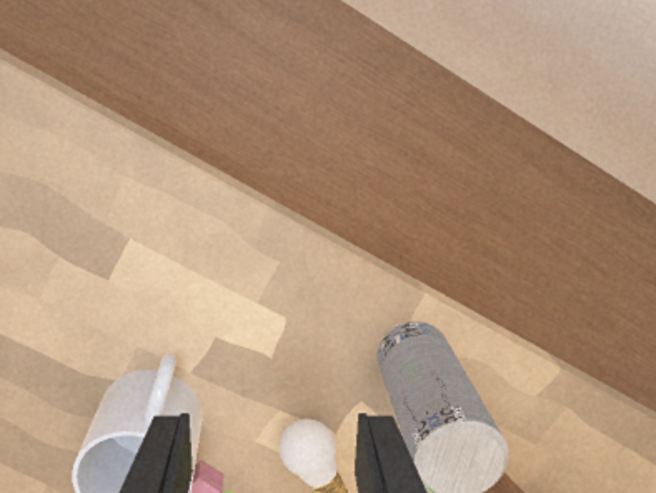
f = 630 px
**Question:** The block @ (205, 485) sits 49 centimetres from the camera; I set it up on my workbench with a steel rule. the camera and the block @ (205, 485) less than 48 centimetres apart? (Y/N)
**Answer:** N

